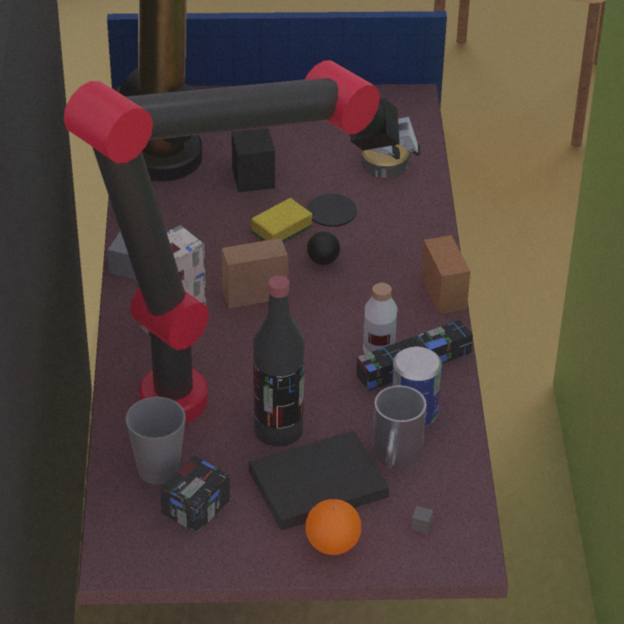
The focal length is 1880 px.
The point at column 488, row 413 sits 4.1 m from the camera.
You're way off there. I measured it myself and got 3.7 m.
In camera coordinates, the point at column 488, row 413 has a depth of 3.7 m.
